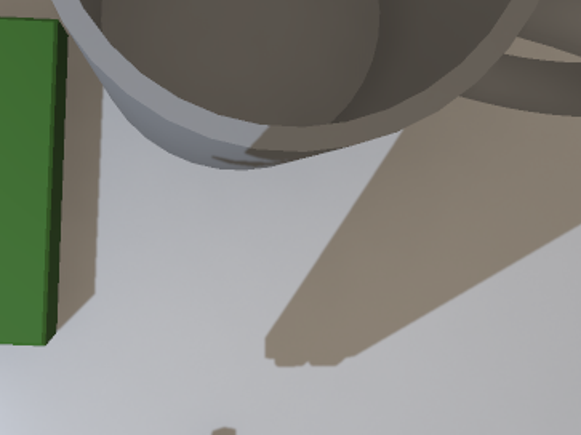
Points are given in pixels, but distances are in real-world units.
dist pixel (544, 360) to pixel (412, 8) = 9 centimetres
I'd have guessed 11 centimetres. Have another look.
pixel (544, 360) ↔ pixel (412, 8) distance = 9 centimetres
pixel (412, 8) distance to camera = 15 centimetres
